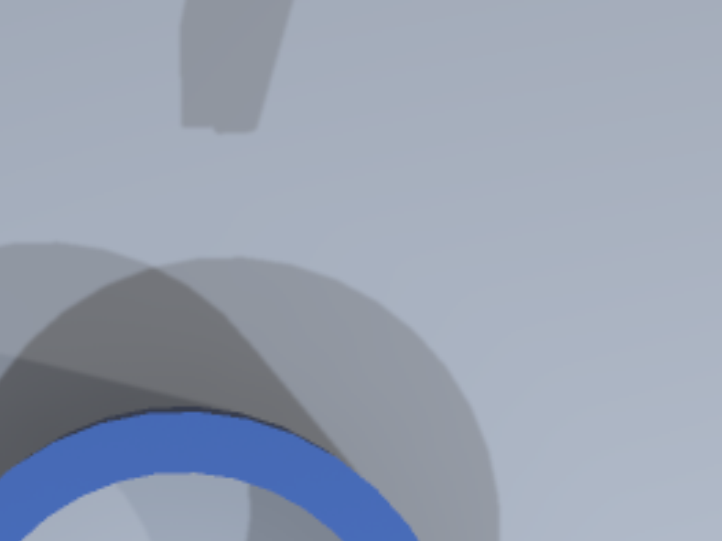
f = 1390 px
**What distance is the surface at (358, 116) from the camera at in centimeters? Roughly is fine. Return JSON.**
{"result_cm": 26}

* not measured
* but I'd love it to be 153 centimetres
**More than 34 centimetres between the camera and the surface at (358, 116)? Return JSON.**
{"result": false}

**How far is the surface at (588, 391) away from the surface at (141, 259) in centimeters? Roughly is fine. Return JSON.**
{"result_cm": 9}

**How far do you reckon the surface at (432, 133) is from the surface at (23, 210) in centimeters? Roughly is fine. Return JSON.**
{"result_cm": 8}

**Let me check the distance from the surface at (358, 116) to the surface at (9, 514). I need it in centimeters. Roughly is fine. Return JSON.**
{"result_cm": 10}

